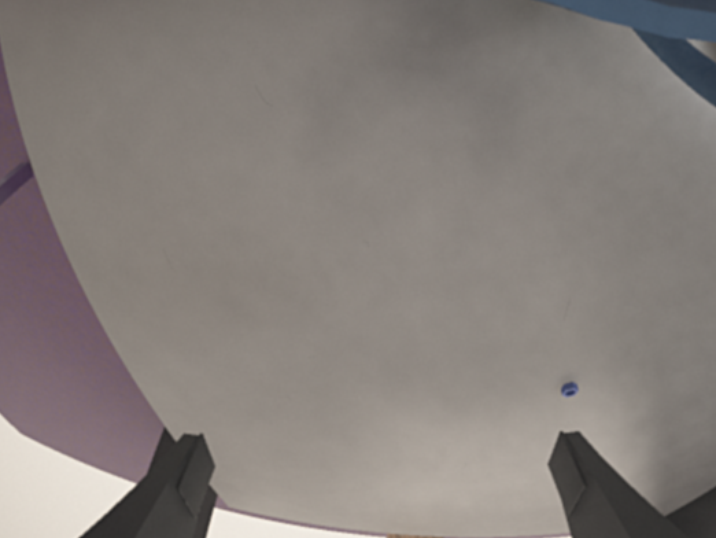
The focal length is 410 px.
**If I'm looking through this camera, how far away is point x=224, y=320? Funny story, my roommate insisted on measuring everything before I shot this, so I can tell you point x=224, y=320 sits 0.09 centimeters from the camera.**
I think there's been a mix-up: it looks like 21.7 centimeters, not 0.09 centimeters.

